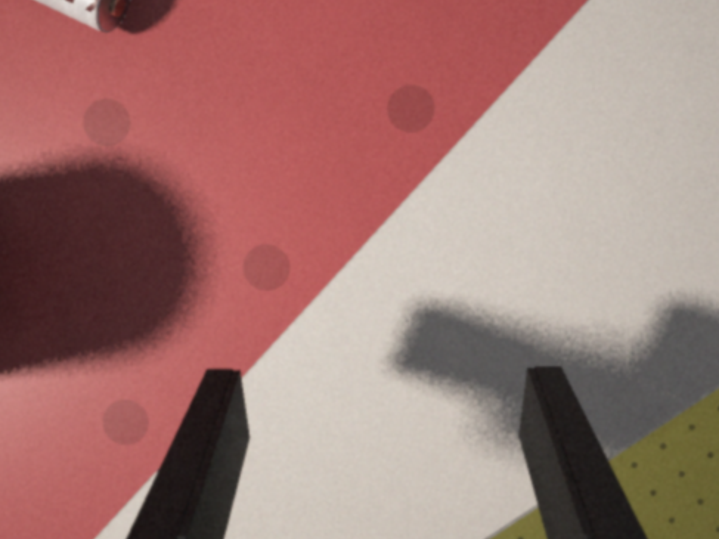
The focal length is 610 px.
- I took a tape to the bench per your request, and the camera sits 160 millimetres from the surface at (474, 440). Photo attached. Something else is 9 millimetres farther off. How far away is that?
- 169 millimetres
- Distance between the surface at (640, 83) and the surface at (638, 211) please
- approx. 33 millimetres
